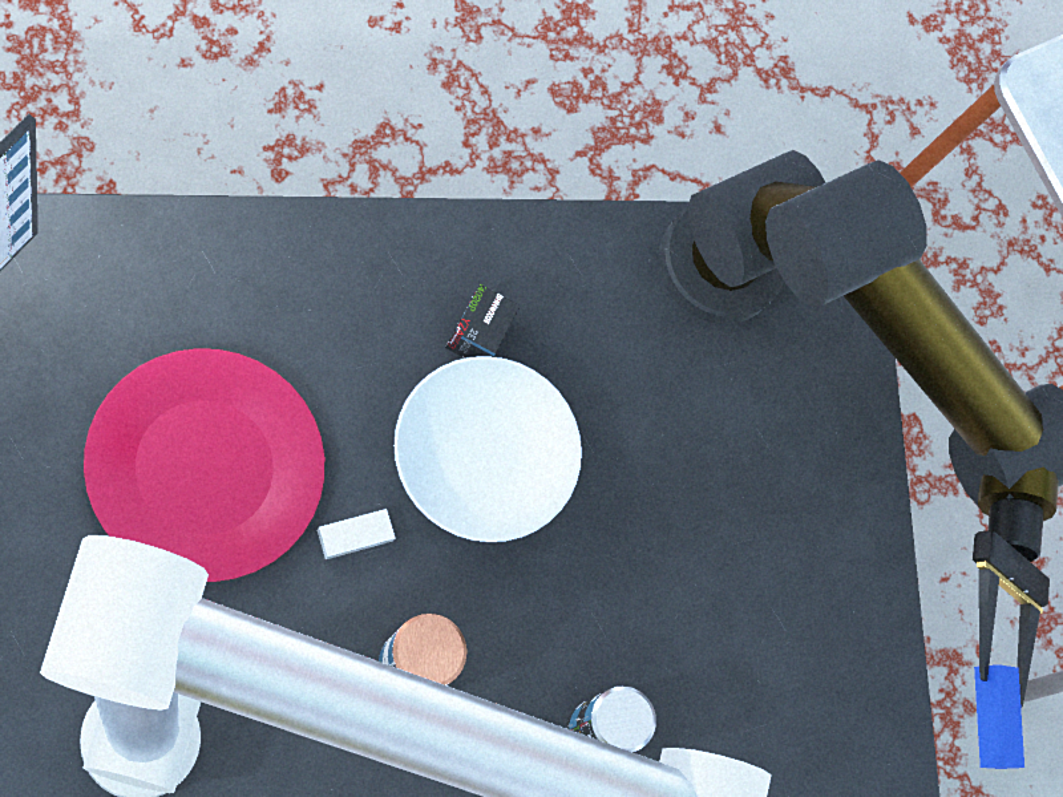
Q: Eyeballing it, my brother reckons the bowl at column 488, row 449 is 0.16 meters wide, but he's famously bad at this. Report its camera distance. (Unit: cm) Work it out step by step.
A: Physical size ≈ 19.8 cm
Edge pixels: (421, 382), (554, 515)
Size in the image = √((554 - 421)² + (515 - 382)²) = 188 px
Focal length ≈ 2210 px
Depth = focal length × physical size / size in the image = 2210 × 19.8 / 188 = 232.8 cm
